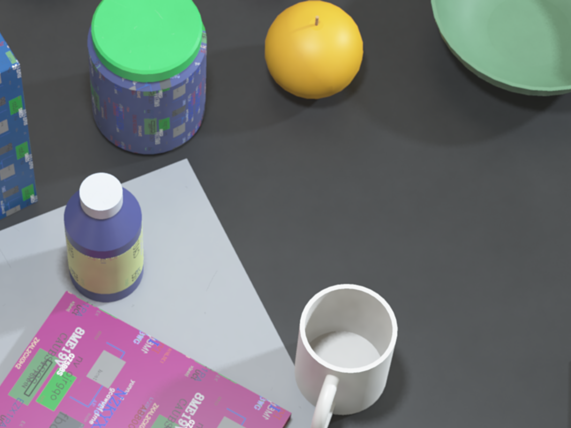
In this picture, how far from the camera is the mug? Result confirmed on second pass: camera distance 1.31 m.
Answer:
1.31 m
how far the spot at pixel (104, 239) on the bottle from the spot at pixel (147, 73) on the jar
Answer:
0.12 m
